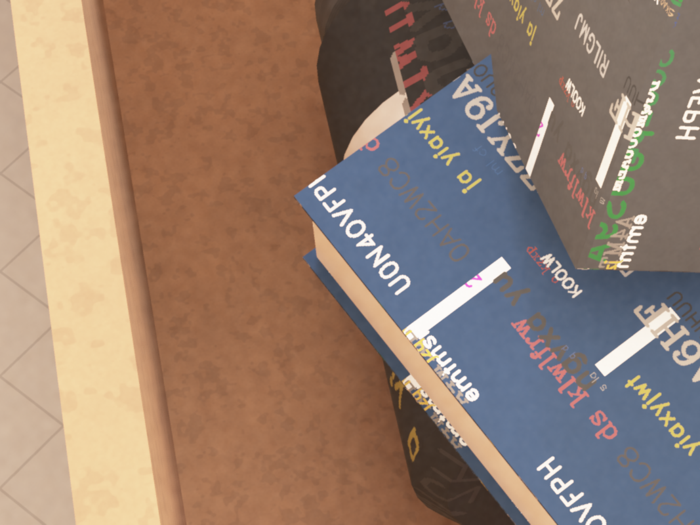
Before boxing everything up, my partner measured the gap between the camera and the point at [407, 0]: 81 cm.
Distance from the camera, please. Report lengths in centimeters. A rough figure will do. 81 cm
